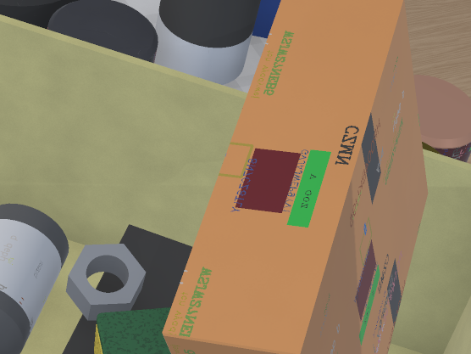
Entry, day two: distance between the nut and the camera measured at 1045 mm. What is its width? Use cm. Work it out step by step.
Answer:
Depth = 104.5 cm (given)
Endpoints: (75, 302), (134, 257)
Size in the image = √((134 − 75)² + (302 − 257)²) = 74 px
Focal length ≈ 1390 px
Physical size = depth × size in the image / focal length = 104.5 × 74 / 1390 = 5.6 cm
